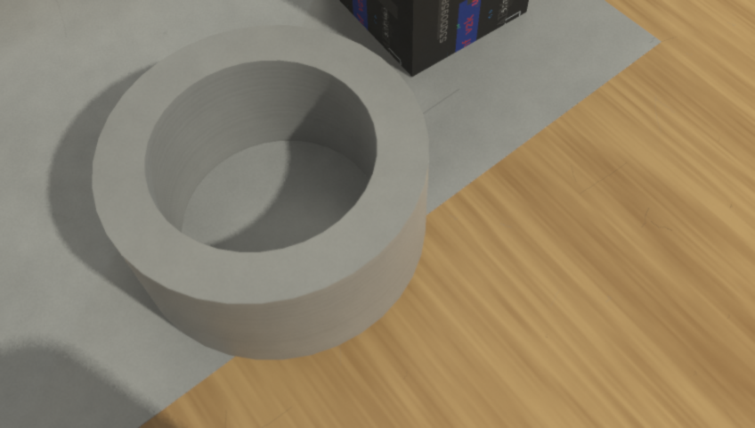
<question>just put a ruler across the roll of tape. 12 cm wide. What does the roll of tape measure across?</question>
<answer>12 cm wide.</answer>
